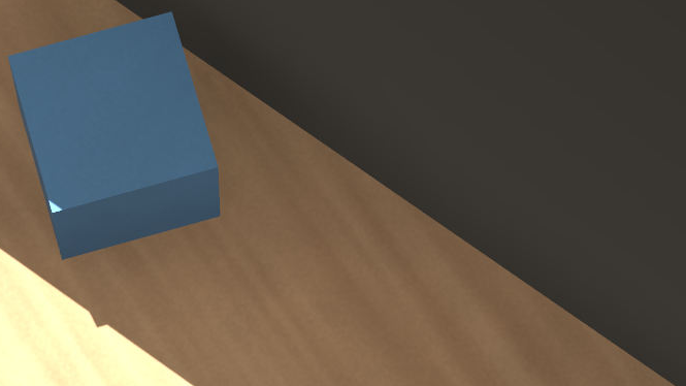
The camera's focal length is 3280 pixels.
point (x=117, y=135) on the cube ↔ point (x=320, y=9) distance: 0.048 metres
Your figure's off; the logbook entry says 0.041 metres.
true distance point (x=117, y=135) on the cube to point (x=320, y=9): 0.041 metres
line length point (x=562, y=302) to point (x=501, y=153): 0.046 metres
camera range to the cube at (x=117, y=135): 0.45 metres
